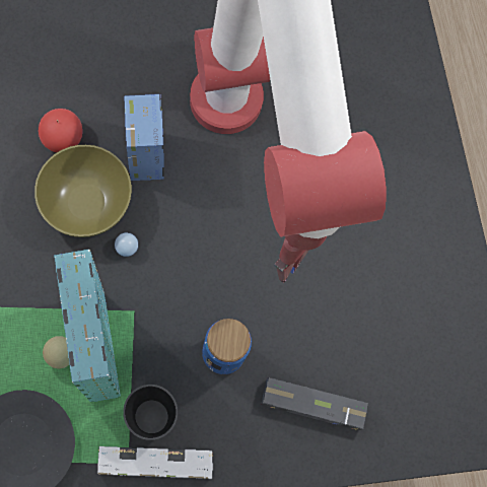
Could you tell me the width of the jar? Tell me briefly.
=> The width of the jar is 0.07 m.
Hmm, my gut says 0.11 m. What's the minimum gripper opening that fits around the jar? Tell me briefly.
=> The width across the jar works out to 0.07 m.
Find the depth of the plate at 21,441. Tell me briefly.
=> Relative to the camera, the plate at 21,441 sits at a depth of 1.47 m.
